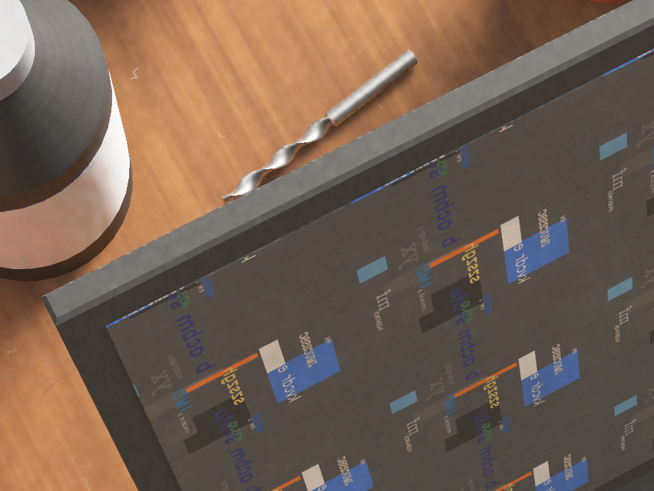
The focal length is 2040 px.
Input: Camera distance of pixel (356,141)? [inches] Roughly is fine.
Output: 16
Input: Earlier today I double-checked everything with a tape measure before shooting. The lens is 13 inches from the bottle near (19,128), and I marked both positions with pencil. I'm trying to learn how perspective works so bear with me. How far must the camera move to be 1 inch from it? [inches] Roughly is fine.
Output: 12
